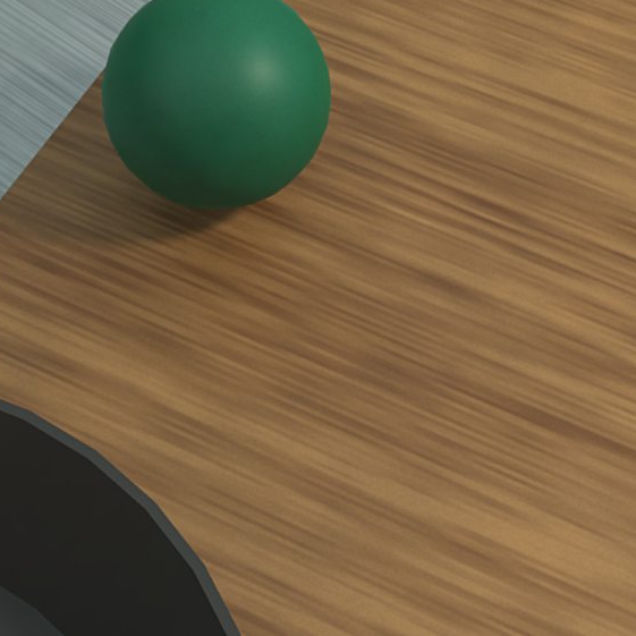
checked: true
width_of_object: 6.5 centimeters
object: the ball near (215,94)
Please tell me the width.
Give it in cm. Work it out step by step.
True size ≈ 6.5 cm (from the question)
No estimate is needed, so the answer is 6.5 cm.
